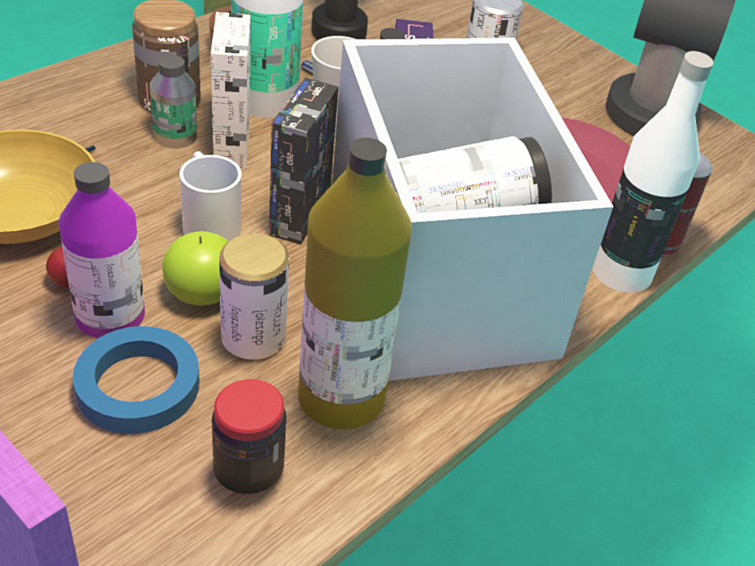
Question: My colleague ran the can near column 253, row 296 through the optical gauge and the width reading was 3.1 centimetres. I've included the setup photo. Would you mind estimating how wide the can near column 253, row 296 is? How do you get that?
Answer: Physical size: about 3.1 cm (from the question)
There's nothing to calculate: the width is 3.1 cm.
